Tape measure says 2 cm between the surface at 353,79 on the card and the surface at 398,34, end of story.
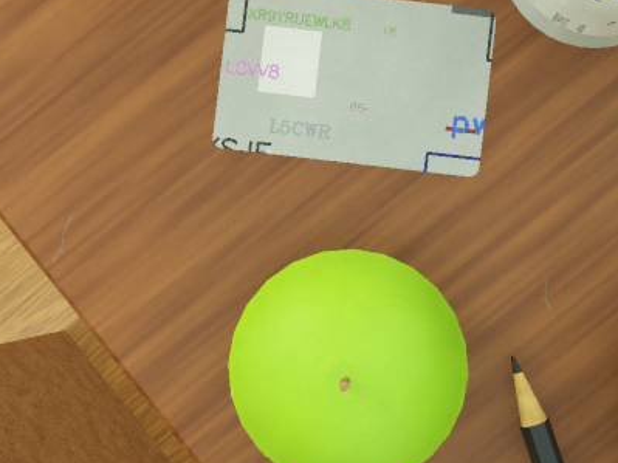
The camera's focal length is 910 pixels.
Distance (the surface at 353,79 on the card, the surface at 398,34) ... 2 cm
